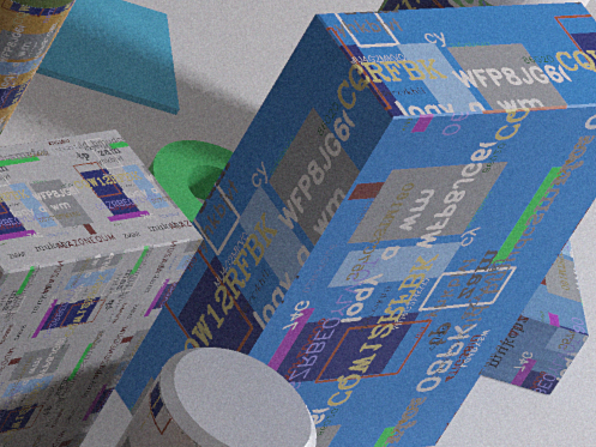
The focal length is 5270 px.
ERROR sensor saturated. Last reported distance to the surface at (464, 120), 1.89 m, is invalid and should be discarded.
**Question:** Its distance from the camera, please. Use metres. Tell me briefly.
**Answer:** 2.07 m, roughly.

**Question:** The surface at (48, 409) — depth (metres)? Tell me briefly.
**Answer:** 2.02 m from the camera.

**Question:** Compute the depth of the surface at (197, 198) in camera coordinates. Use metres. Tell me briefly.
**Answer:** 2.31 m or so.

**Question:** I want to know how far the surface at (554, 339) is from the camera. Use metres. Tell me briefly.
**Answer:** Roughly 2.3 m.

